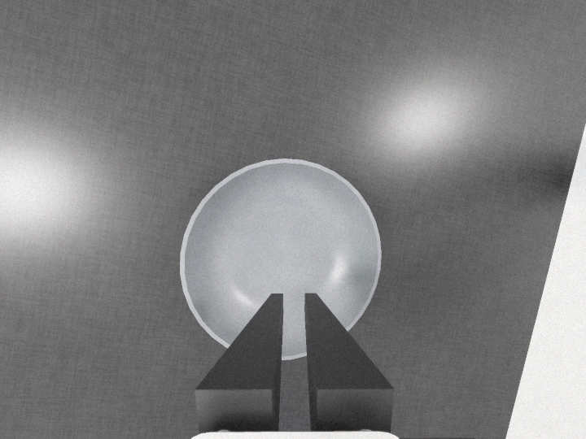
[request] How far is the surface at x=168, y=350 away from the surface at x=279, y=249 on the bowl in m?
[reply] My estimate is 0.122 meters.
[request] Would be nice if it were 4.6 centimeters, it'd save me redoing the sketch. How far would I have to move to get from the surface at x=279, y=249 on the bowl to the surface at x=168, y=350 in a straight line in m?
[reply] 0.122 meters
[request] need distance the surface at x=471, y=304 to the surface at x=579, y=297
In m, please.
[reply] Roughly 1.396 meters.
